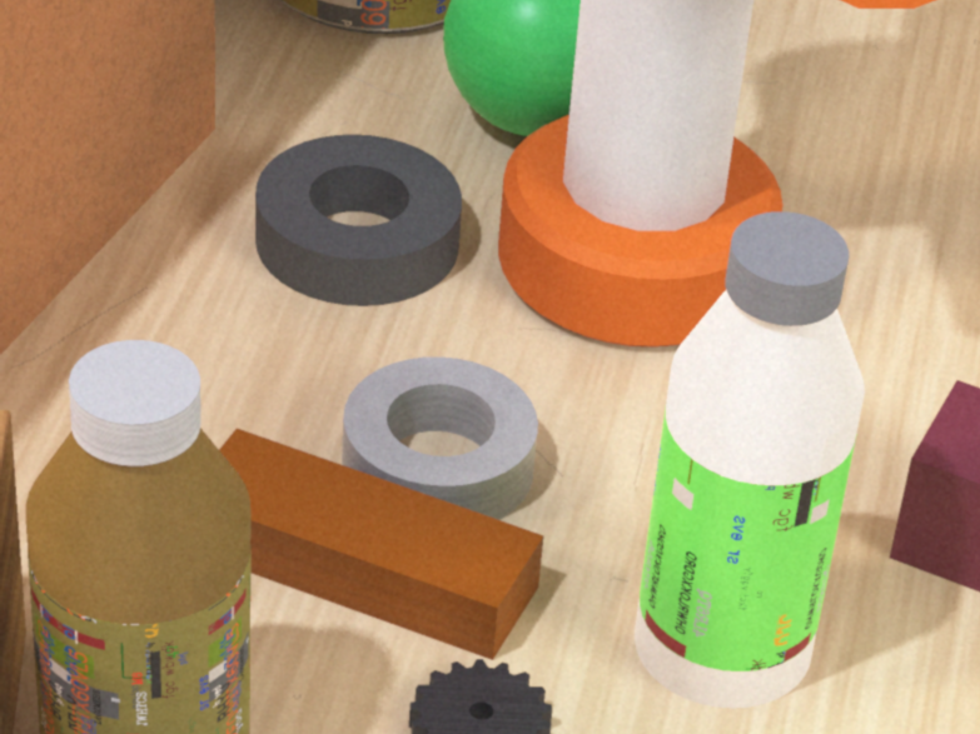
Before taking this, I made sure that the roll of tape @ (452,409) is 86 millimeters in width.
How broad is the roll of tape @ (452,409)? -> 86 millimeters
